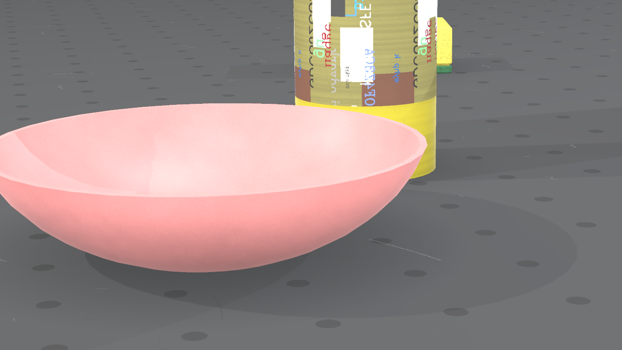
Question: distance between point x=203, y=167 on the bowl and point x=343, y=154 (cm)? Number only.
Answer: 7.1

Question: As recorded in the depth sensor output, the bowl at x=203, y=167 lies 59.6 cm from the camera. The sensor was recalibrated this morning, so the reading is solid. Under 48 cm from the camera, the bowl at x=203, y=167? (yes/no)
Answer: No.

